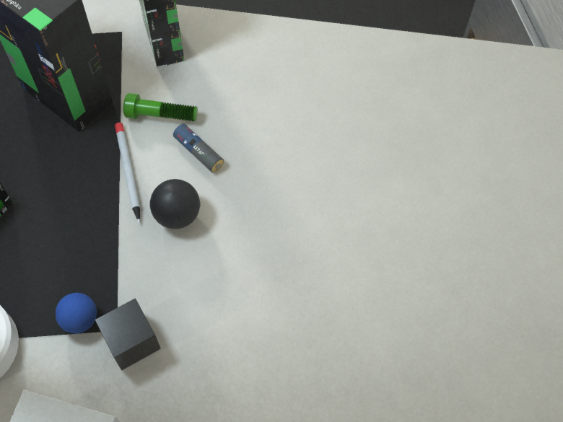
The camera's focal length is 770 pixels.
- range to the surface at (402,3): 2216 millimeters
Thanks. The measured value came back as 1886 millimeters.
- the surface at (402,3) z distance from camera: 1886 millimeters
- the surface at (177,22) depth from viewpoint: 785 millimeters
